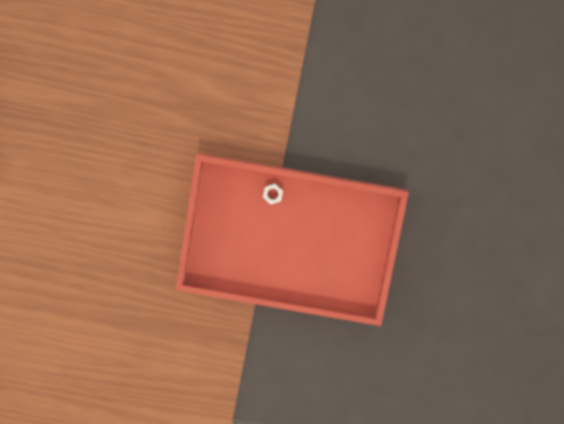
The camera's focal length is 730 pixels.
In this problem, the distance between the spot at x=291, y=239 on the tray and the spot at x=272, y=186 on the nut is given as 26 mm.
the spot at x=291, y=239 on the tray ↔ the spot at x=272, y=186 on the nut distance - 26 mm
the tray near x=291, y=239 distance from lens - 327 mm
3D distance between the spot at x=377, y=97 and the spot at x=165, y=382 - 163 mm
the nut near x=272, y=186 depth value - 319 mm
